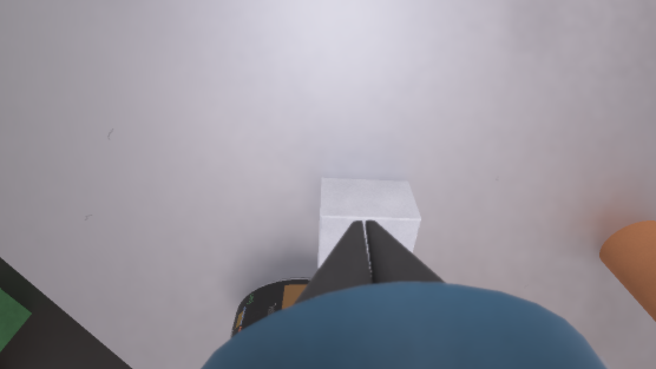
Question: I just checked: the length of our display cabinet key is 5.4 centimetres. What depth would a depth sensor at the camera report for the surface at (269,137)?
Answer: 15.5 centimetres

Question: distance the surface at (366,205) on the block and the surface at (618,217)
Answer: 15 centimetres

